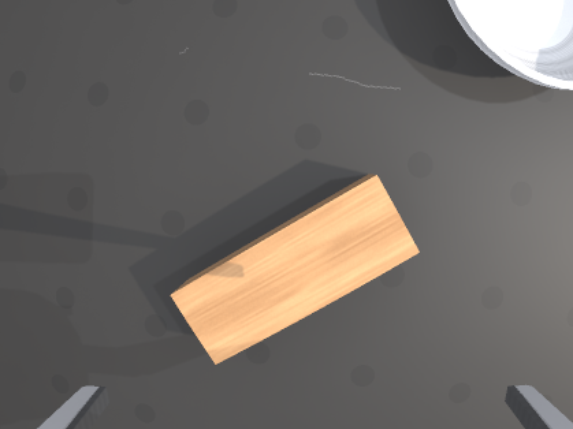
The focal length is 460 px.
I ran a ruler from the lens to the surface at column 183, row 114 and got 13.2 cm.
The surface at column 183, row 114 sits 13.2 cm from the camera.
